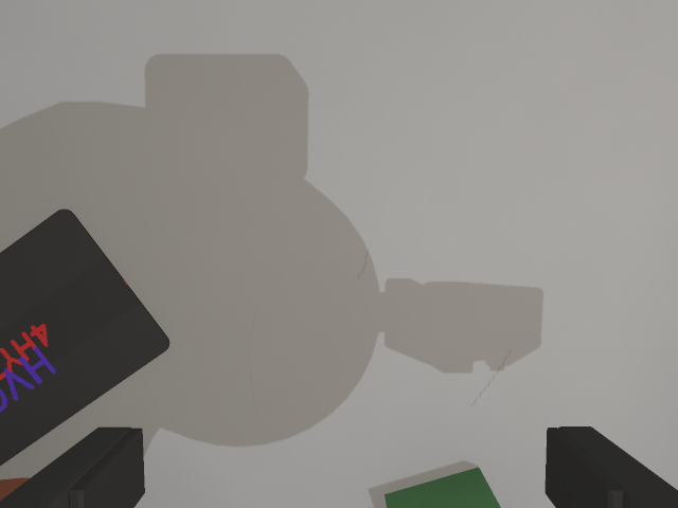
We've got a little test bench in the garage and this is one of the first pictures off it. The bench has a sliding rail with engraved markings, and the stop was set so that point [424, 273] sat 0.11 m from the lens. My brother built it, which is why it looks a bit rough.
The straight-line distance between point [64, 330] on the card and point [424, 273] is 0.09 m.
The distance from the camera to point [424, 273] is 0.11 m.
